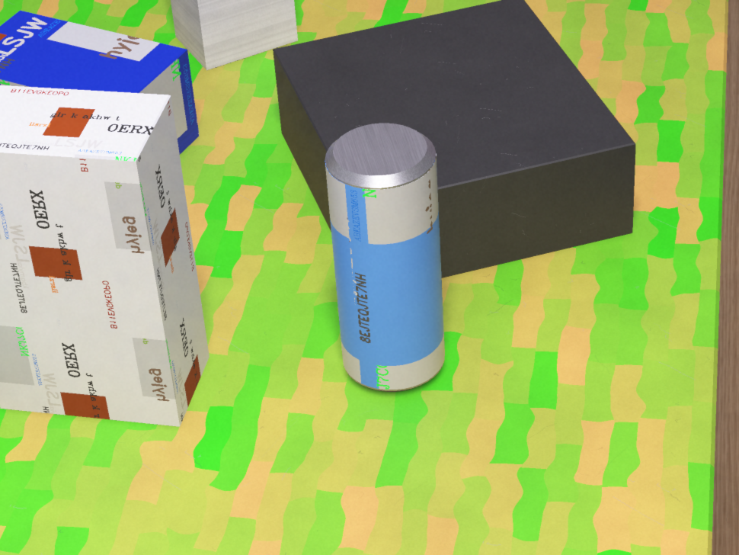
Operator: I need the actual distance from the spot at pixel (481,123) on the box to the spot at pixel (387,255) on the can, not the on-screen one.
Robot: About 16.8 cm.
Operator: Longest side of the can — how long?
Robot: About 13.9 cm.
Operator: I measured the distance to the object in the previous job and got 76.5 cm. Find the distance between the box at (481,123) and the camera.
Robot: About 103.8 cm.
